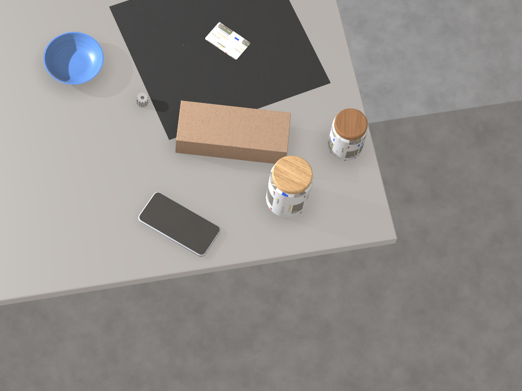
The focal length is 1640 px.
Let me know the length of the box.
0.8 feet
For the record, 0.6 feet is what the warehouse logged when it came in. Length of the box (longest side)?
0.6 feet
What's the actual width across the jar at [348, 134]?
0.2 feet
